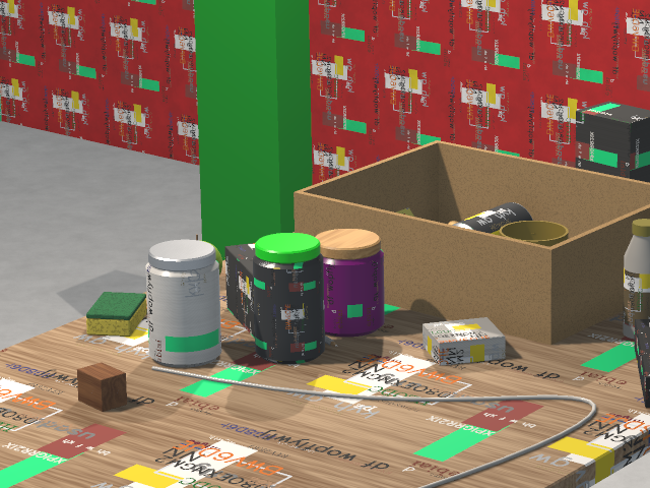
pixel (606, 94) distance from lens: 595 centimeters
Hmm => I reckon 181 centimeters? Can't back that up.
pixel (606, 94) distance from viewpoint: 595 centimeters
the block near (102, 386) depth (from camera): 308 centimeters
